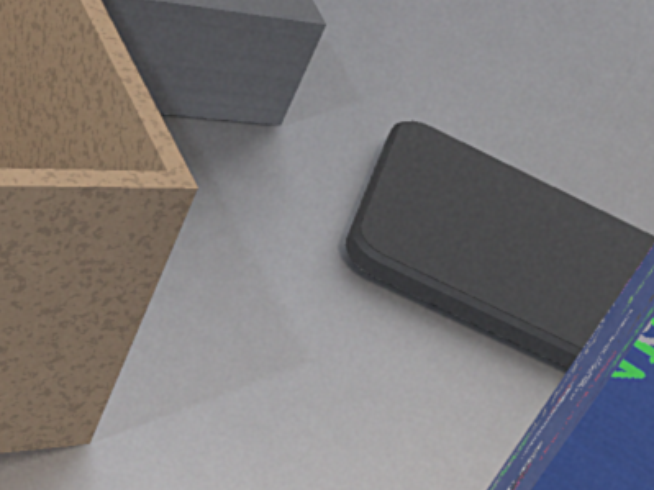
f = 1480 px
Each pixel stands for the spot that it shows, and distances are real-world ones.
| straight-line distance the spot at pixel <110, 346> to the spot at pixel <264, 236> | 0.1 m. |
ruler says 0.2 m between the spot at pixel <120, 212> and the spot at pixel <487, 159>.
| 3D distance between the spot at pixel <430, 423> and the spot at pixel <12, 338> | 0.12 m. |
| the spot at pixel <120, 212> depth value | 0.28 m. |
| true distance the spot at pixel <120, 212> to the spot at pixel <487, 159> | 0.2 m. |
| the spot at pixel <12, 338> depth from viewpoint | 0.29 m. |
